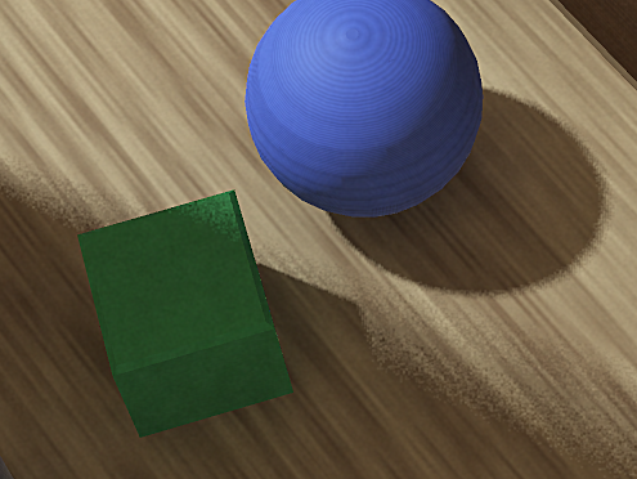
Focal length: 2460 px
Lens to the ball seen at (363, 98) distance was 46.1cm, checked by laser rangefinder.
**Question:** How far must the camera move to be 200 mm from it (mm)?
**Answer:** Going by the figure you gave, it's 261 mm.

